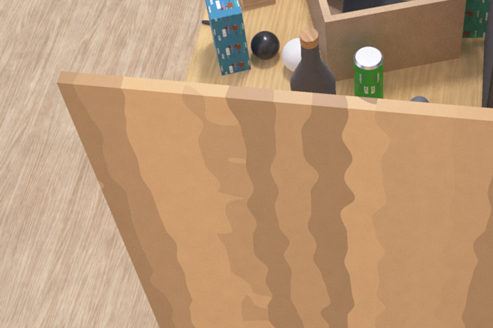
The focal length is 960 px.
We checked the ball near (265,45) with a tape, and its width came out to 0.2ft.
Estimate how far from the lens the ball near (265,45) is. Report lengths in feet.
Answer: 6.6ft
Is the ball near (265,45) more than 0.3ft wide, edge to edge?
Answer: Nope
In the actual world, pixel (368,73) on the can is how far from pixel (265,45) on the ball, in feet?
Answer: 0.9ft
